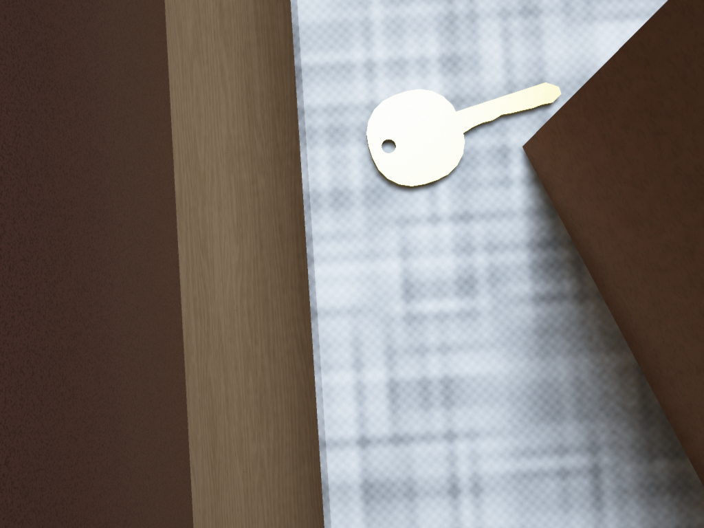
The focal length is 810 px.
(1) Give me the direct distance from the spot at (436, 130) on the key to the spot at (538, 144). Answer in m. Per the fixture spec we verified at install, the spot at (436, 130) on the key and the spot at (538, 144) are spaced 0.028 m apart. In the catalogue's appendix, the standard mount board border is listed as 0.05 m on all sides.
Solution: 0.028 m
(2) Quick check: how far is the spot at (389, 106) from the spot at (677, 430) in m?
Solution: 0.115 m
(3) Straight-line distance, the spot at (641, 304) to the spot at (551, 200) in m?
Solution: 0.042 m
